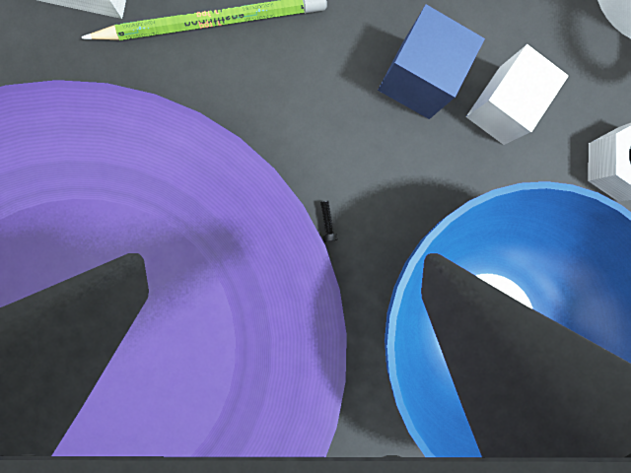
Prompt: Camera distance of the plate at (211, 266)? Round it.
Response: 22cm.

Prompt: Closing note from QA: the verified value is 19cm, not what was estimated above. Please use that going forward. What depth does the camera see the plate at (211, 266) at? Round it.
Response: 19cm.

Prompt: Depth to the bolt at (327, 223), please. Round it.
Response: 19cm.

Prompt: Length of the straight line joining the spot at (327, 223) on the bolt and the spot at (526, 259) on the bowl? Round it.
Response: 10cm.

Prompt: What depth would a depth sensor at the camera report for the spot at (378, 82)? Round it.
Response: 20cm.

